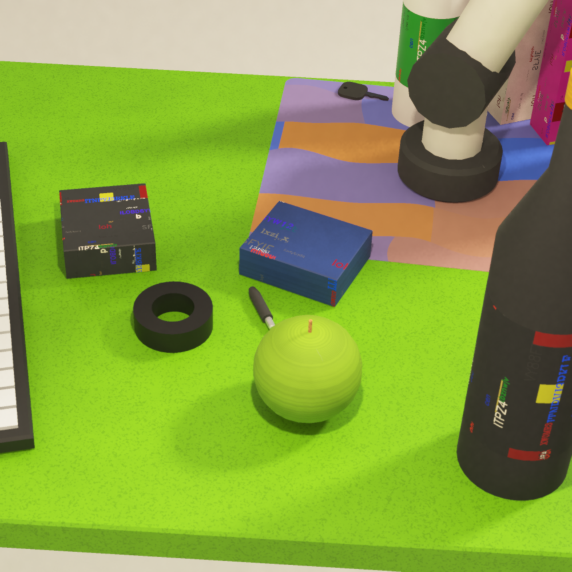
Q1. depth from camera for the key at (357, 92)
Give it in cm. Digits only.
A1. 118.3

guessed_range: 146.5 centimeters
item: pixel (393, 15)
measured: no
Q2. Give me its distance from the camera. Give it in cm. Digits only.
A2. 314.6

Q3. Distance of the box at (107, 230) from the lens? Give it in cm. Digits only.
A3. 96.7

